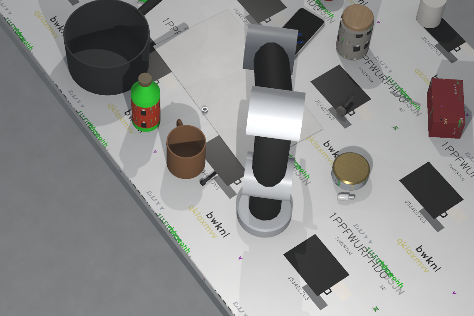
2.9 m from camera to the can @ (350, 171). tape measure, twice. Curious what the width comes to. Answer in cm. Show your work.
Depth = 290.0 cm (your figure)
Endpoints: (332, 167), (368, 175)
Size in pixels = sqrt((368 - 332)^2 + (175 - 167)^2) = 37 px
Focal length: about 1300 px
True size = depth * size in pixels / focal length = 290.0 * 37 / 1300 = 8.3 cm
